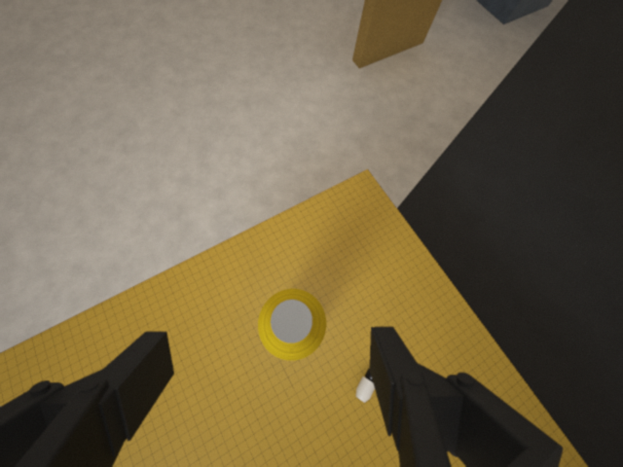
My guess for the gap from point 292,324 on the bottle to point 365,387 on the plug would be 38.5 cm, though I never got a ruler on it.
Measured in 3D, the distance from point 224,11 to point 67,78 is 84.2 cm.
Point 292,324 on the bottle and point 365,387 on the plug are 20.4 cm apart.
